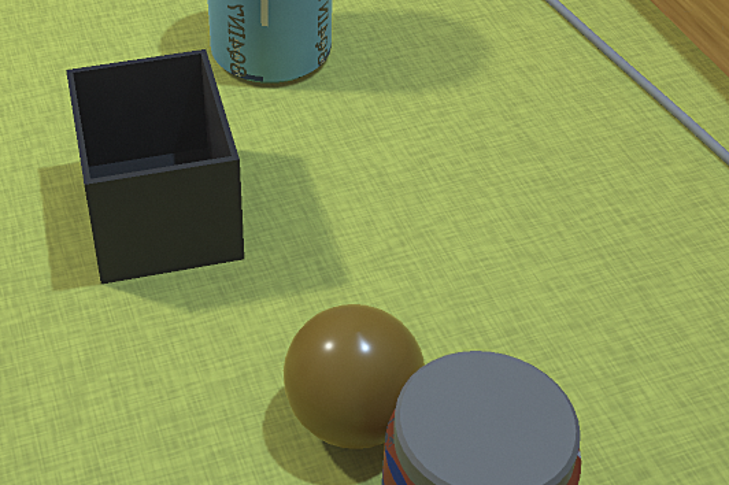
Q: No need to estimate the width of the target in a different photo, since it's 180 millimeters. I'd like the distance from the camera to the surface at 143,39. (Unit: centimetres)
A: 81.4
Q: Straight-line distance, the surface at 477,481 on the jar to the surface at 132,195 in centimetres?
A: 24.9
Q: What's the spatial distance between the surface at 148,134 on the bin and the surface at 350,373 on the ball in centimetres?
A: 24.1
